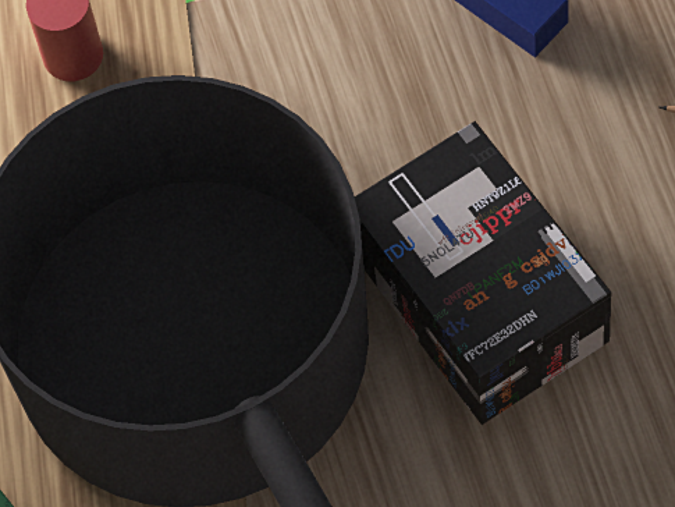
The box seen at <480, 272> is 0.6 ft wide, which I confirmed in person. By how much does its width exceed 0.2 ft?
0.4 ft
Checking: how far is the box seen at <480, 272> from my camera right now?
6.8 ft
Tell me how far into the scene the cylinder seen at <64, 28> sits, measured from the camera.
7.1 ft
